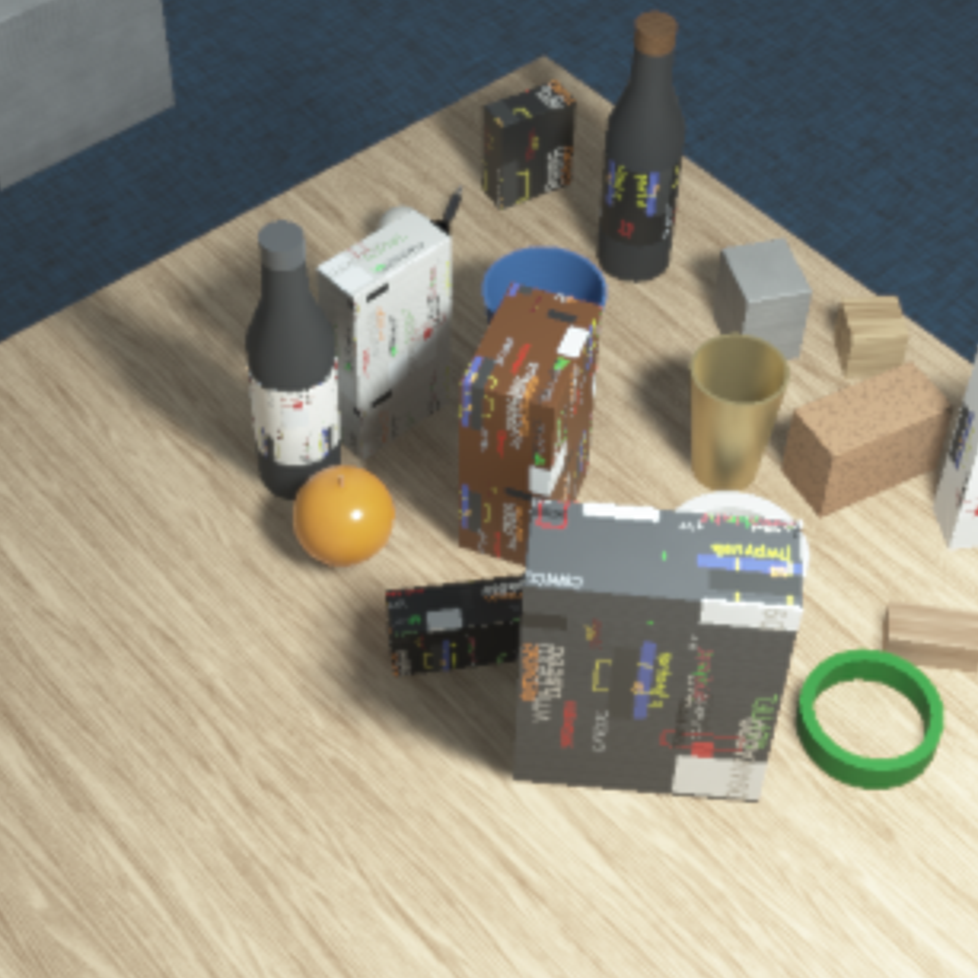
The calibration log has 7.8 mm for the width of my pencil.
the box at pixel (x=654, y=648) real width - 155 mm
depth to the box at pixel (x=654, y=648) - 1149 mm
